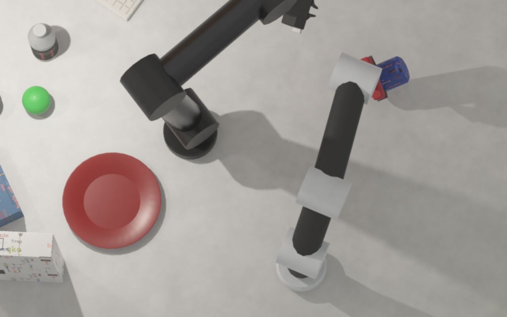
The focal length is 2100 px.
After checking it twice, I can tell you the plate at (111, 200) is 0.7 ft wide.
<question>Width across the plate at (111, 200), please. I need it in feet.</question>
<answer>0.7 ft</answer>
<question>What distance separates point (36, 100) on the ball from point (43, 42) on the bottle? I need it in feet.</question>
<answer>0.4 ft</answer>
